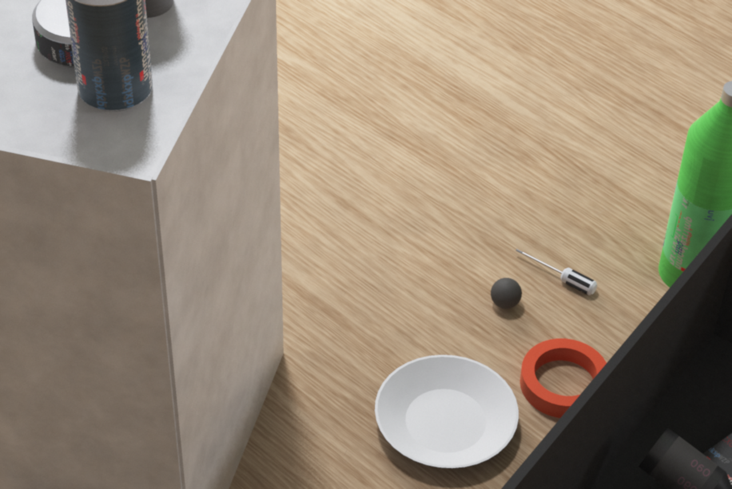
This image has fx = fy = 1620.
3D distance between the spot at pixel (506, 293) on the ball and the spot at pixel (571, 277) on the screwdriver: 10 centimeters
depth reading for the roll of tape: 200 centimeters
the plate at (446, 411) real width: 17 centimeters
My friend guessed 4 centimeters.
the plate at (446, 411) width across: 17 centimeters
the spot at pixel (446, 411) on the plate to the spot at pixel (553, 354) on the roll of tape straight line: 16 centimeters
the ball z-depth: 204 centimeters
